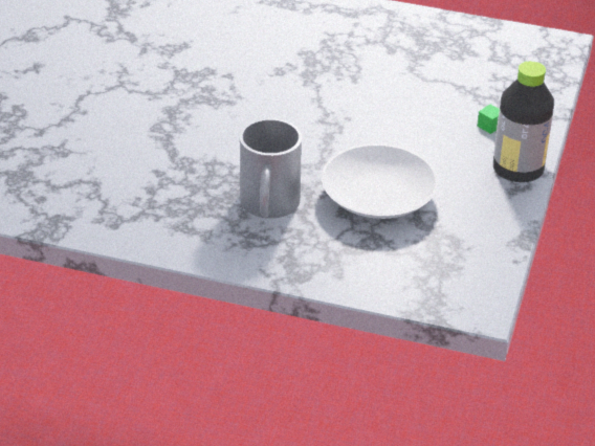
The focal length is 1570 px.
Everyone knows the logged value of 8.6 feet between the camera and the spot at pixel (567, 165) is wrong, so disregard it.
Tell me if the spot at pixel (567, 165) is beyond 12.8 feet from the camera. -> no
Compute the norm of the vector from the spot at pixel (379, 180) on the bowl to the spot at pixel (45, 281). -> 4.3 feet
